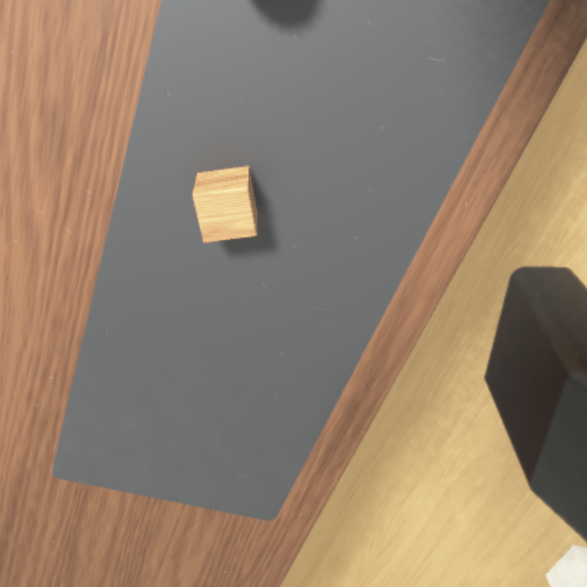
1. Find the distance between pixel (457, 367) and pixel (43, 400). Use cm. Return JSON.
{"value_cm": 129.7}
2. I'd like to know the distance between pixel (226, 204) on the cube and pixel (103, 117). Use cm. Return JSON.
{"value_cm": 9.2}
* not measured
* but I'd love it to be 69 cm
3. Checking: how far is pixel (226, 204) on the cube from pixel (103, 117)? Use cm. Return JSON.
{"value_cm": 9.2}
